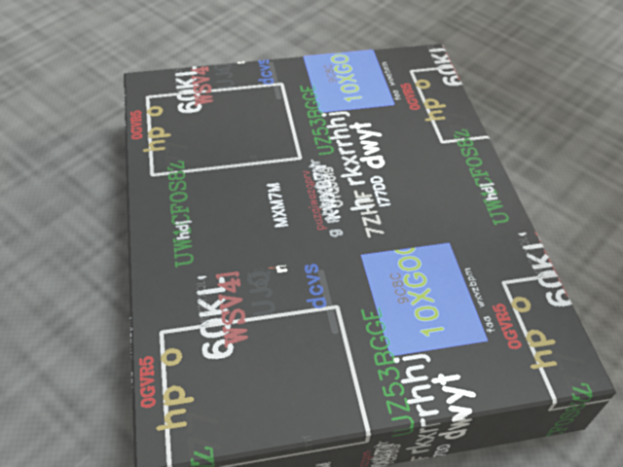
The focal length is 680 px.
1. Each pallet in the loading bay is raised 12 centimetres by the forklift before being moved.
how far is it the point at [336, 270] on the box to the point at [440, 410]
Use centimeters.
4.6 cm.
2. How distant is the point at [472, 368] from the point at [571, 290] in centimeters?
6.3 cm.
